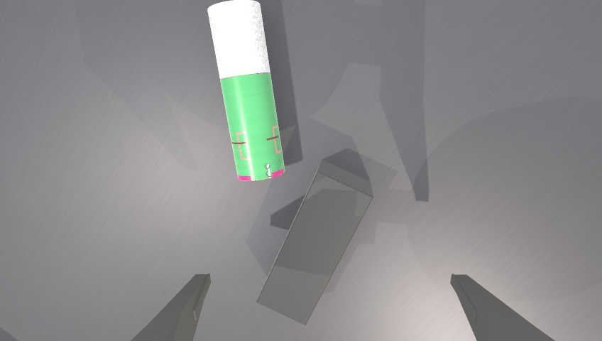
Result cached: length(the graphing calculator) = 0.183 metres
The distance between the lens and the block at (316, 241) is 0.148 metres.
